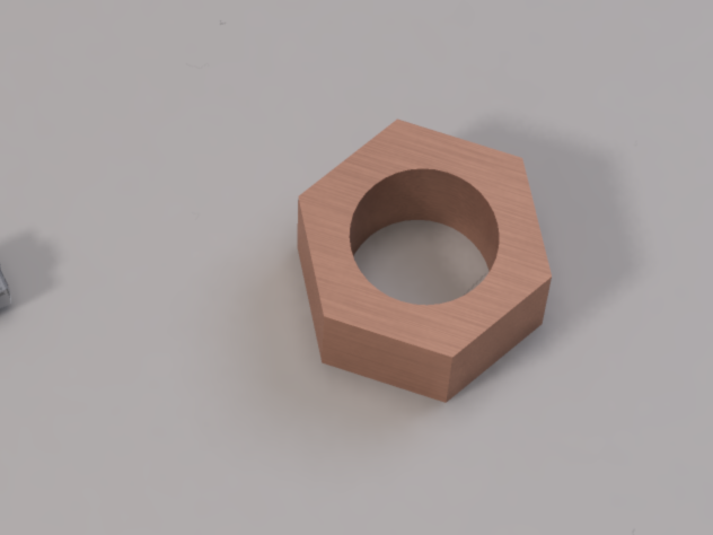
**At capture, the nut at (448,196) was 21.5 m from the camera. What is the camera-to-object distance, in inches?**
I think there's been a mix-up: it looks like 21.5 in, not 21.5 m.

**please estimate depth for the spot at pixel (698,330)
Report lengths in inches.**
21.6 in or so.

